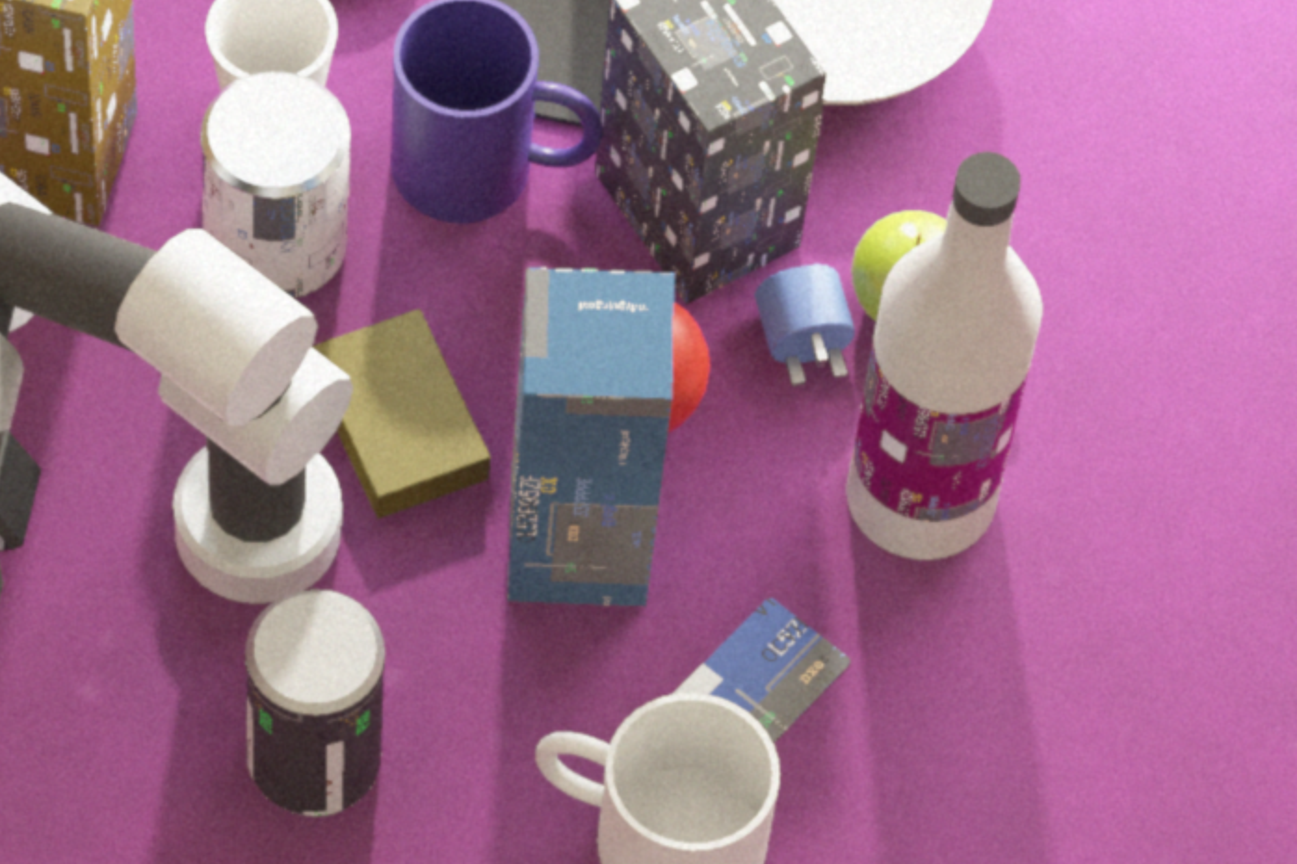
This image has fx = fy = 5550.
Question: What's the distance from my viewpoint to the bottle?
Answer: Approximately 2.62 m.

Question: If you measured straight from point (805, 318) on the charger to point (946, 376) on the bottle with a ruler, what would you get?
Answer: Just about 0.2 m.

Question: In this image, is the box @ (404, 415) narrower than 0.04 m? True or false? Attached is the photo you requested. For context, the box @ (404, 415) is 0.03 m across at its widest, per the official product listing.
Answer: True

